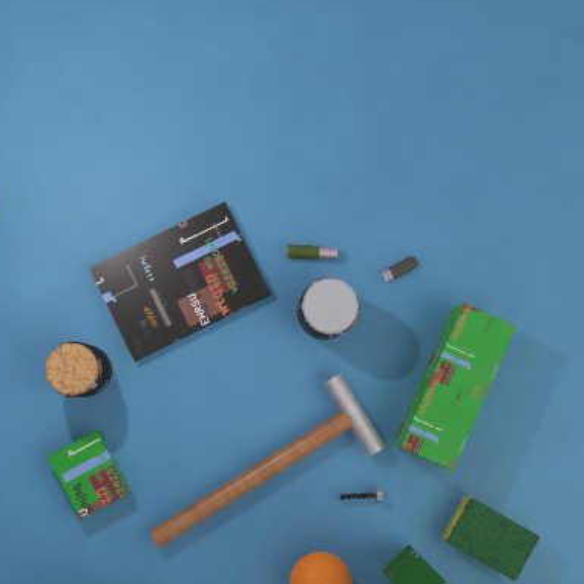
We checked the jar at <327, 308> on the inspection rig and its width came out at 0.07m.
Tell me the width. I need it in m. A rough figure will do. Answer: 0.07
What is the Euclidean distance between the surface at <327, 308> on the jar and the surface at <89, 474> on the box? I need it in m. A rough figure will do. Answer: 0.36
